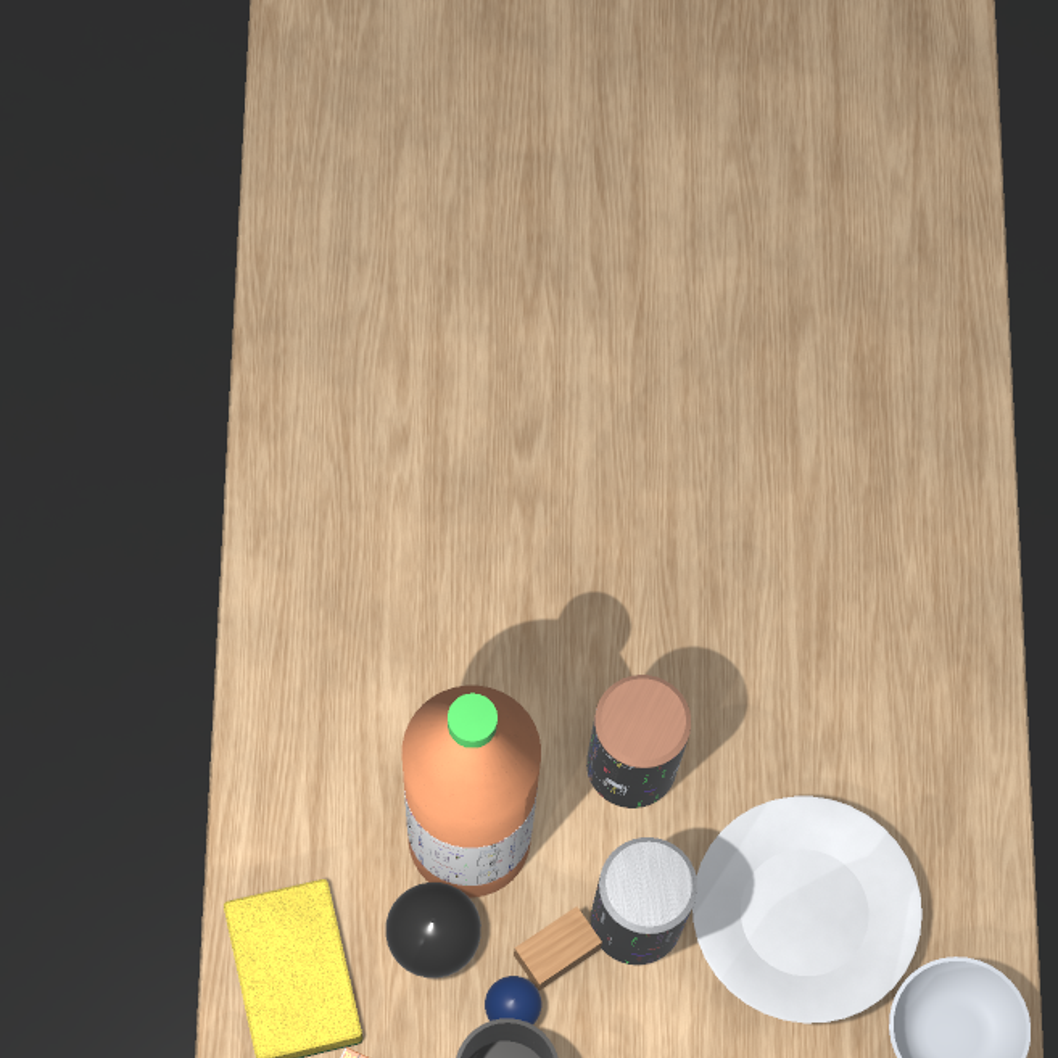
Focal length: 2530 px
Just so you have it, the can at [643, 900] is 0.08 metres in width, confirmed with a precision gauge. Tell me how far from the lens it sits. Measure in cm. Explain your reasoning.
Physical span = 8.0 cm (from the question)
Opposite edges: (598, 886), (688, 916)
Apparent span = sqrt((688 - 598)^2 + (916 - 886)^2) = 95 px
Distance = focal length * physical span / apparent span = 2530 * 8.0 / 95 = 213.1 cm
